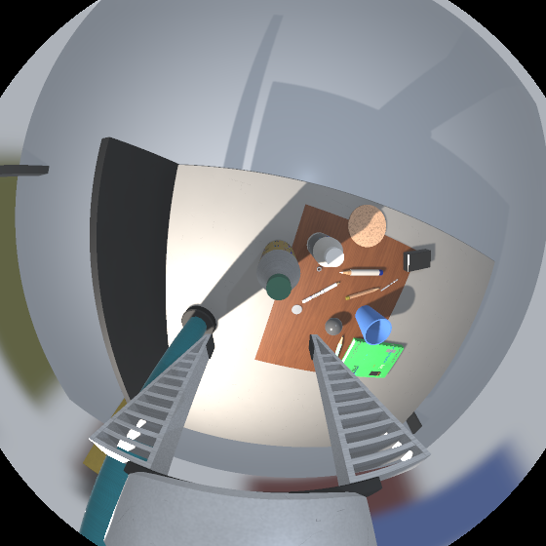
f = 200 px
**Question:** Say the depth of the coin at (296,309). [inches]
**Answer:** roughly 18.4 inches

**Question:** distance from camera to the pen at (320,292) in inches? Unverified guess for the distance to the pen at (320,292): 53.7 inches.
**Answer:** roughly 17.6 inches

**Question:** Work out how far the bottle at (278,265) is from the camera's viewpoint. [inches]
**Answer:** roughly 10.4 inches

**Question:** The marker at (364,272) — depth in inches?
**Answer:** roughly 16.7 inches

